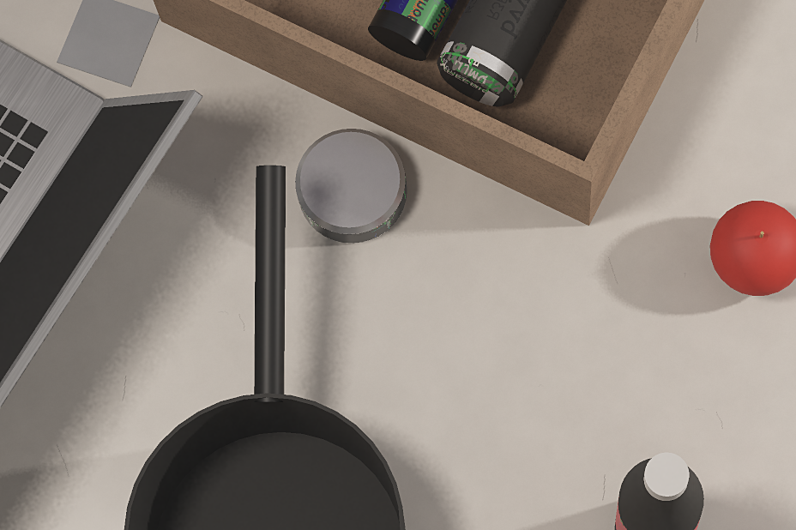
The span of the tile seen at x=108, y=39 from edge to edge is 0.06 m.
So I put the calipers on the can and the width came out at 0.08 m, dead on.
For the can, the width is 0.08 m.
